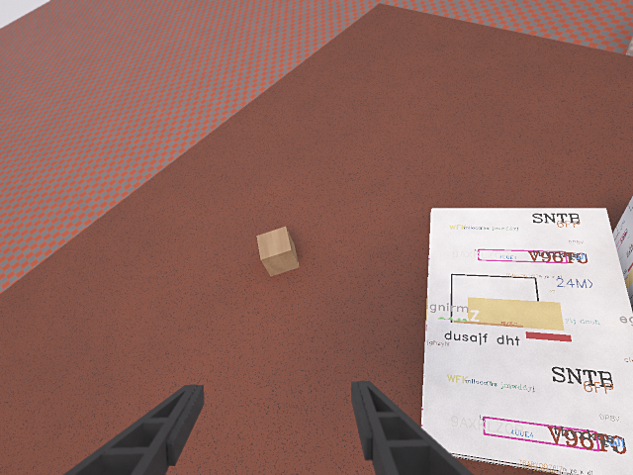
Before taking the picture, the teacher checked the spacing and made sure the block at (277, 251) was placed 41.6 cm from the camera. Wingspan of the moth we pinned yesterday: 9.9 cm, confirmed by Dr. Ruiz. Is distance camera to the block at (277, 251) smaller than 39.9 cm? No.
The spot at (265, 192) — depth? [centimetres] 51.6 cm.
